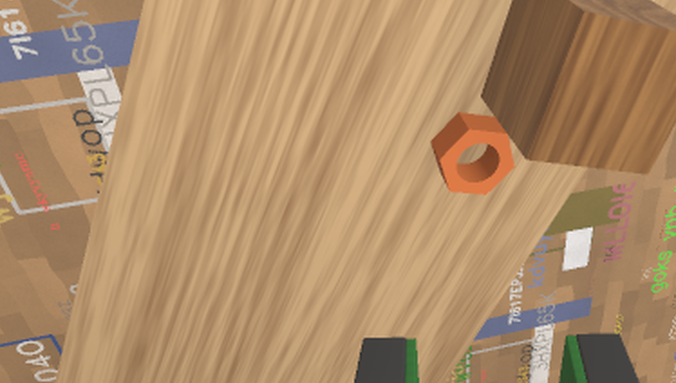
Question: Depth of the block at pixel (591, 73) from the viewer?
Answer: ~219 mm

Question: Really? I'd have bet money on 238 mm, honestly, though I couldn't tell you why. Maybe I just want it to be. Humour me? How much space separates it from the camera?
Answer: ~219 mm

